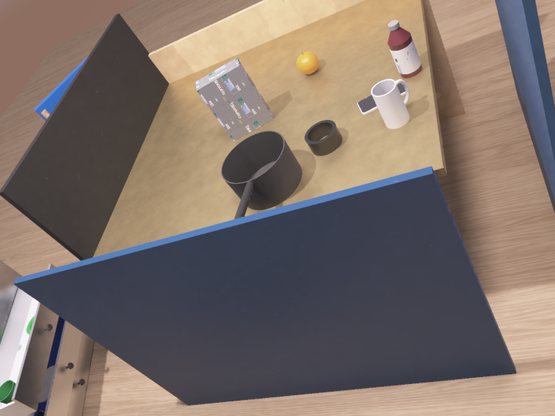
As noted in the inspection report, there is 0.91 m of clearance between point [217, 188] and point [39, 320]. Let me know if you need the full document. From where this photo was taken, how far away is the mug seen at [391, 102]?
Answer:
about 1.28 m
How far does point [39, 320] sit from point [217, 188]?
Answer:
0.91 m
